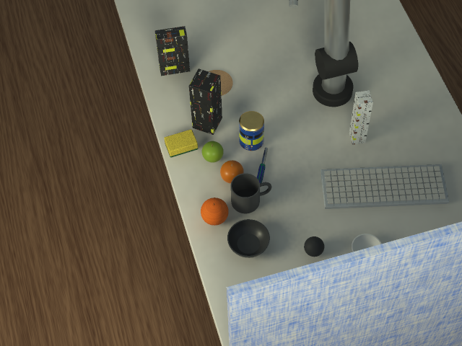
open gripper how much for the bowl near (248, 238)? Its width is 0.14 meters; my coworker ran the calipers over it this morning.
0.14 meters
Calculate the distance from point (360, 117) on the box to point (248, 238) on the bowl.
0.57 meters
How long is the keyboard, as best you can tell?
0.42 meters
